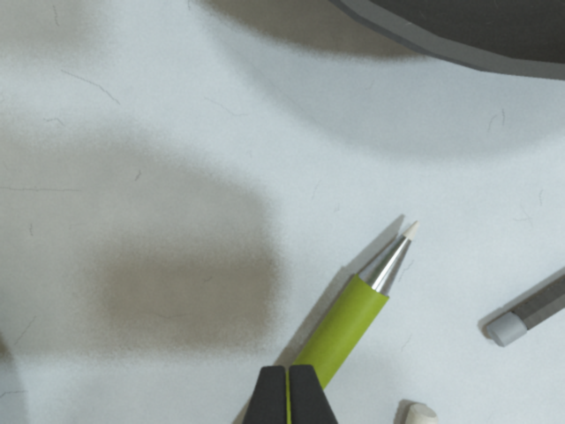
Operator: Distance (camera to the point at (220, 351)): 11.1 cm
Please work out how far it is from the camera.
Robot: 11.1 cm
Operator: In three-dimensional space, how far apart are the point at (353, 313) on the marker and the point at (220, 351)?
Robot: 3.7 cm
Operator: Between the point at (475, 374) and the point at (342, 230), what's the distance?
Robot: 5.2 cm
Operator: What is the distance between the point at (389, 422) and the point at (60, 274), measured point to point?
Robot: 9.4 cm
